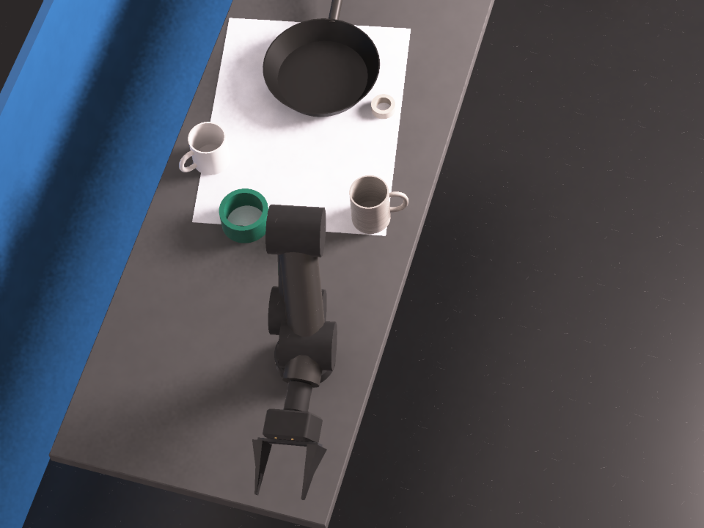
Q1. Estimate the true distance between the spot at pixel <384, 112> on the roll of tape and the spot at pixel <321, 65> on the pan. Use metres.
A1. 0.19 m.

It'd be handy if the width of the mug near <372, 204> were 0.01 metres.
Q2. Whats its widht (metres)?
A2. 0.1 m.

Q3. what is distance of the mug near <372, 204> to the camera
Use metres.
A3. 3.53 m.

